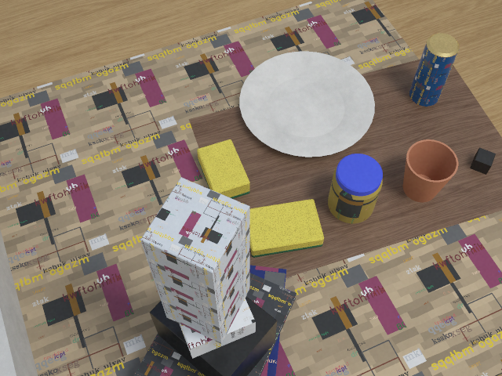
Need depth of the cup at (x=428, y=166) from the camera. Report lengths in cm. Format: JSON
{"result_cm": 100}
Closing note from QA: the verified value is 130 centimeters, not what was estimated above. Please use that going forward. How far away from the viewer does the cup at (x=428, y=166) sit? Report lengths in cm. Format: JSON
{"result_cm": 130}
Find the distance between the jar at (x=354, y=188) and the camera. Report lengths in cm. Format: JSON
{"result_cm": 116}
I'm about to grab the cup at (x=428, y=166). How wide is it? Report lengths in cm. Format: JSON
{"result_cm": 10}
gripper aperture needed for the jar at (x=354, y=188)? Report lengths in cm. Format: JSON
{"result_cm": 9.1}
